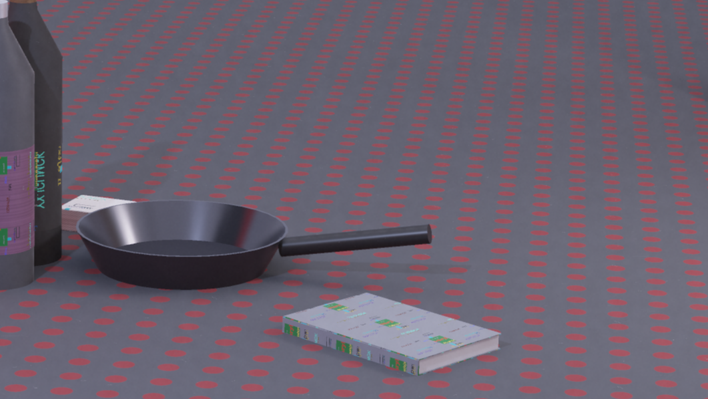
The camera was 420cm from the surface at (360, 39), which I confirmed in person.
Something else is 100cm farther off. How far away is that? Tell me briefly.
That would be 520cm.
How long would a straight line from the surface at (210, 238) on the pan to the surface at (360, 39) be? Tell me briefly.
Straight line: 129cm.
